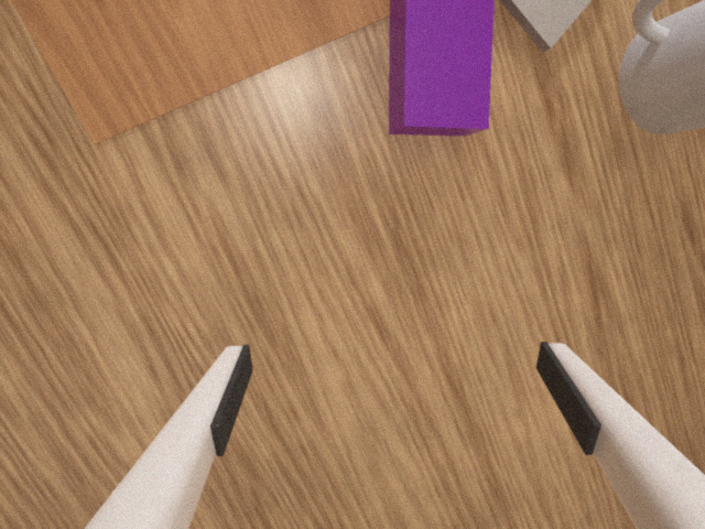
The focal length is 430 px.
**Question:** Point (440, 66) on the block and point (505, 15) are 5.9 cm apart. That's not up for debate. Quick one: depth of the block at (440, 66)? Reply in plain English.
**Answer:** 18.3 cm from the camera.

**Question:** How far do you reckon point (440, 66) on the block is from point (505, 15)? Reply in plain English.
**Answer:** Straight line: 5.9 cm.

